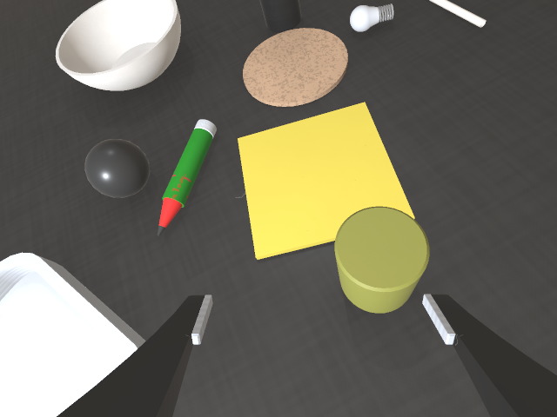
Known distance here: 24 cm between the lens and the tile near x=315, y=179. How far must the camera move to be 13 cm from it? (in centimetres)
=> 11 cm
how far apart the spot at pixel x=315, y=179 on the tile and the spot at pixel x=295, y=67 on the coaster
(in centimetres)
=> 12 cm
